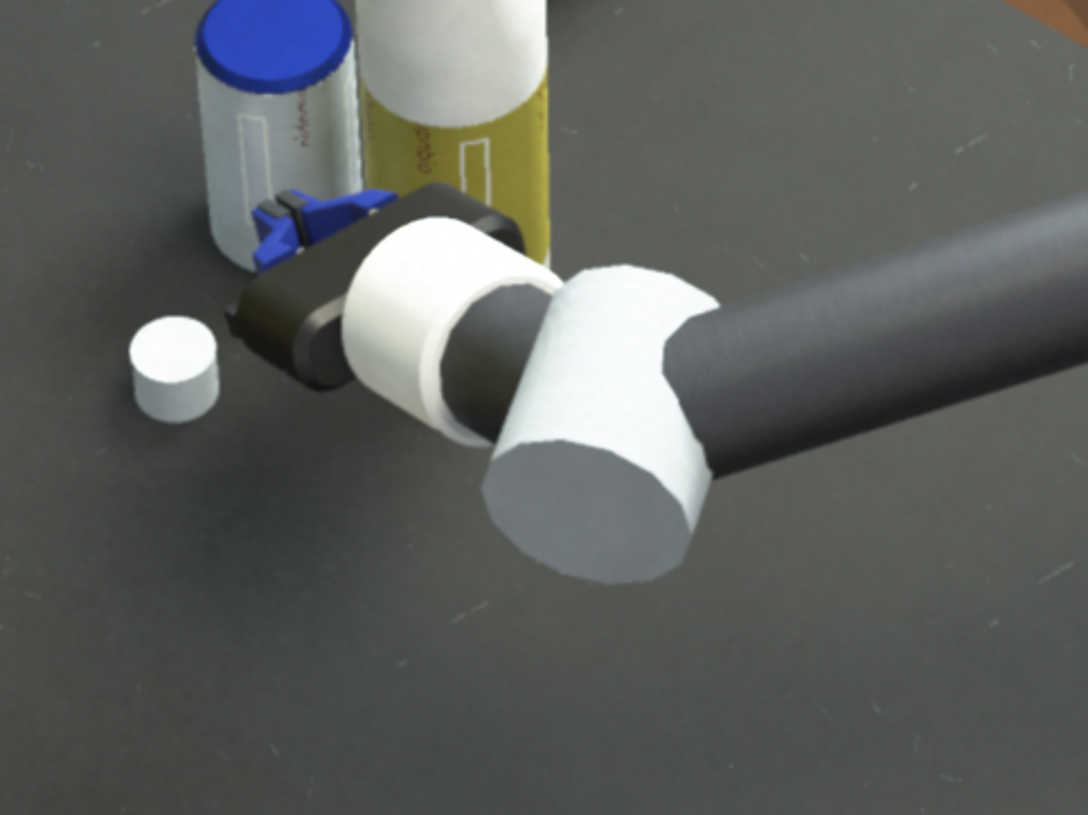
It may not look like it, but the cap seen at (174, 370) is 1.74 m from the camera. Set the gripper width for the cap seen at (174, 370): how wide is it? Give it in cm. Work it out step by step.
Distance from the camera ~ 174.0 cm (as stated)
Edge pixels: (132, 373), (216, 366)
Size in pixels = sqrt((216 - 132)**2 + (373 - 366)**2) = 84 px
Focal length ~ 4720 px
Actual size = distance from the camera * size in pixels / focal length = 174.0 * 84 / 4720 = 3.1 cm
